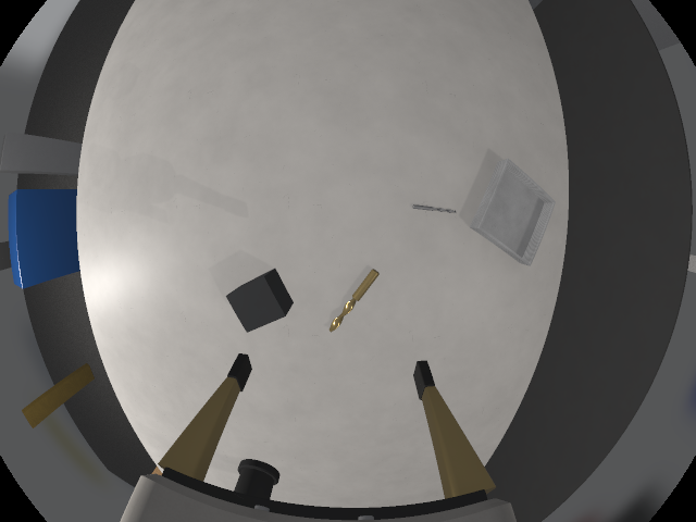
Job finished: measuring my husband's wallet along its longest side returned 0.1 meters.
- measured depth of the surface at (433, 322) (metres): 0.31
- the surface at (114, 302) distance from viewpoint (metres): 0.305
